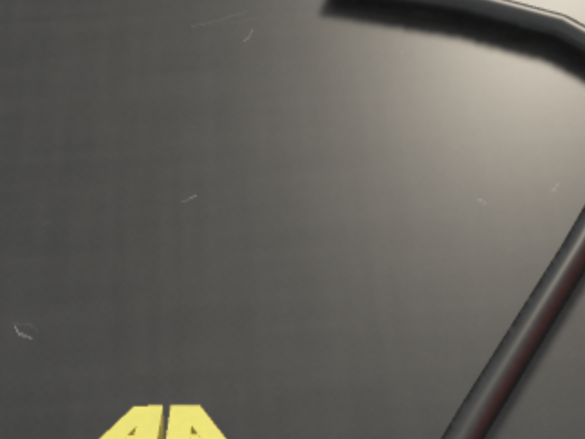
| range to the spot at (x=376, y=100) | 26.1 cm. |
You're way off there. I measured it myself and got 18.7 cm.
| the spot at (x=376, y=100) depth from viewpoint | 18.7 cm. |
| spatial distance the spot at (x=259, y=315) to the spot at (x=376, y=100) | 4.6 cm. |
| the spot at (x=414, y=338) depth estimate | 16.1 cm. |
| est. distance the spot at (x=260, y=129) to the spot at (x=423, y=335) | 4.6 cm. |
